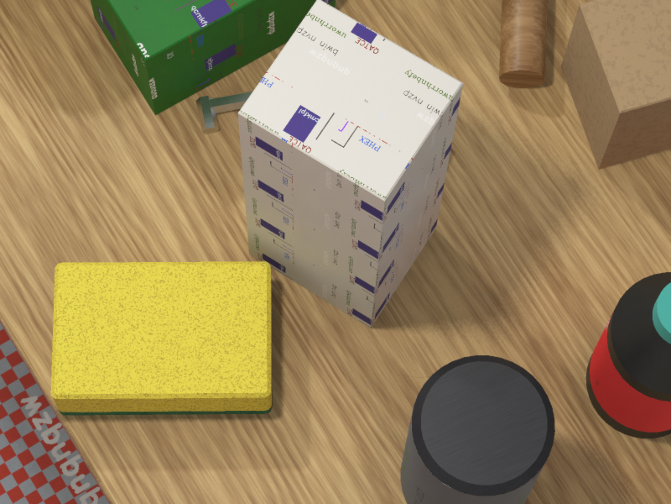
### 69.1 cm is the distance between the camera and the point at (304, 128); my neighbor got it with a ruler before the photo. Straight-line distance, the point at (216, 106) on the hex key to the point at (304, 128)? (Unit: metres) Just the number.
0.165

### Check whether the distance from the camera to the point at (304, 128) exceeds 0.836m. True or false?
False.

